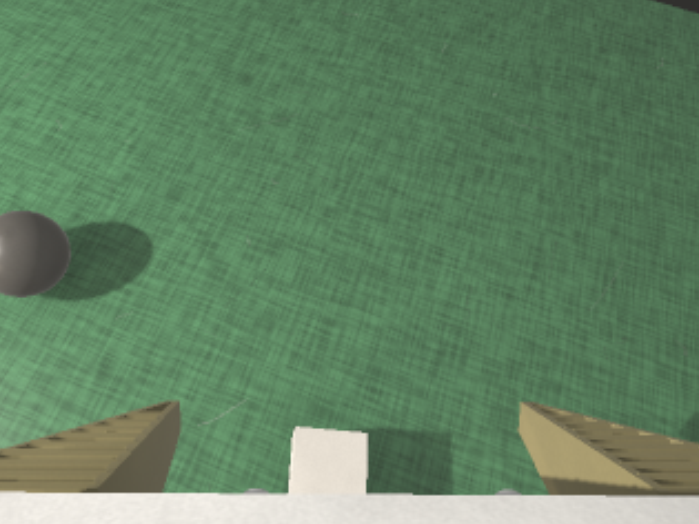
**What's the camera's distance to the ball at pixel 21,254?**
22.4 centimeters

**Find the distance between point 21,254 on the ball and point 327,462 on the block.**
16.5 centimeters

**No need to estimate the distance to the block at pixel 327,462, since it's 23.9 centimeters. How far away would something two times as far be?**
47.8 centimeters

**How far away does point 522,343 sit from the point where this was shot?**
31.3 centimeters

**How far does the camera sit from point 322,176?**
33.9 centimeters

